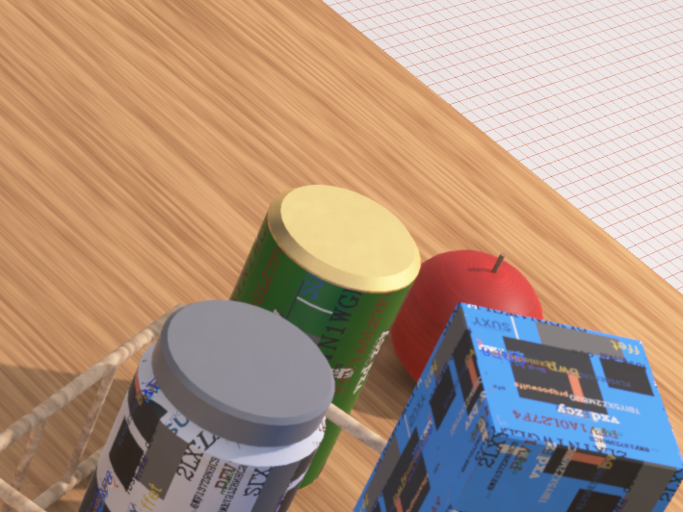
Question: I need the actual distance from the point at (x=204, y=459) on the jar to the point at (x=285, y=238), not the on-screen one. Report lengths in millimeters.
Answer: 118

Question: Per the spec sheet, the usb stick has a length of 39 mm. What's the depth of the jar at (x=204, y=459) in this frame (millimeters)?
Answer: 896

